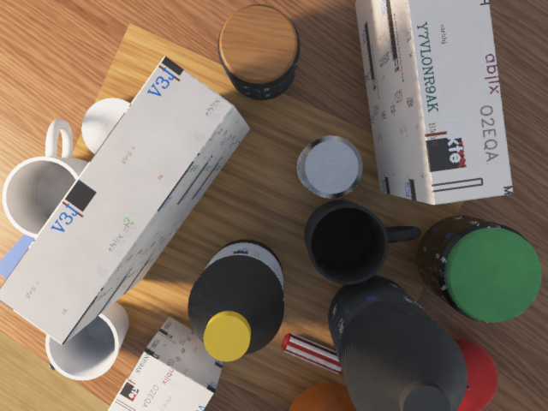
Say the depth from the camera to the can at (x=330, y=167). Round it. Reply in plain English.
The depth of the can at (x=330, y=167) is 69 cm.

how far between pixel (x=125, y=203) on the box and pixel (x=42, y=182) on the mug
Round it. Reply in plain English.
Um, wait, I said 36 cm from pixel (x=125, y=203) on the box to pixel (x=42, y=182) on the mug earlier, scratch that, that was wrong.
In the real scene, pixel (x=125, y=203) on the box and pixel (x=42, y=182) on the mug are separated by 33 cm, point to point.

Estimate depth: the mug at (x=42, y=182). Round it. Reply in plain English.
The range from the camera to the mug at (x=42, y=182) is 82 cm.

